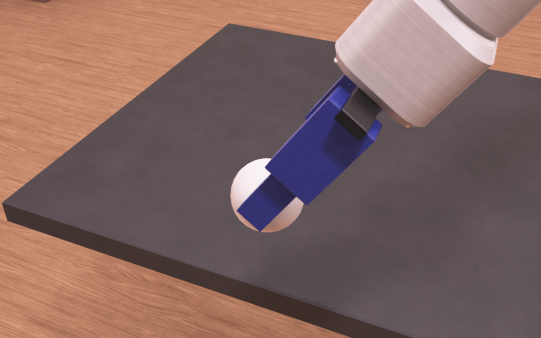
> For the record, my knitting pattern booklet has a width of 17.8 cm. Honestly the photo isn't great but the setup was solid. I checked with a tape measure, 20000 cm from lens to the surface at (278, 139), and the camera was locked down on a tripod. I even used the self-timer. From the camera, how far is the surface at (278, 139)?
20000 cm can't be right. It looks like about 83.7 cm.
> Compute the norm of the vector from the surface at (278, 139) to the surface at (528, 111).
33.4 cm
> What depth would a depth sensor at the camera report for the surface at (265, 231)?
35.7 cm
